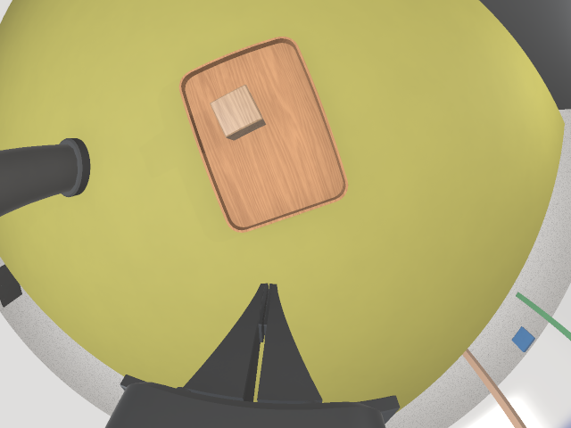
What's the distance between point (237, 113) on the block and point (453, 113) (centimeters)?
27.4
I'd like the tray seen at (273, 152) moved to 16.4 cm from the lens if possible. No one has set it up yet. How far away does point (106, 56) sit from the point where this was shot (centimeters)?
19.5
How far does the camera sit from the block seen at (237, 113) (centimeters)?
18.8
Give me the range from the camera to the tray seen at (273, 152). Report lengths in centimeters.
23.4
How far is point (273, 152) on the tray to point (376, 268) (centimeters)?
19.3
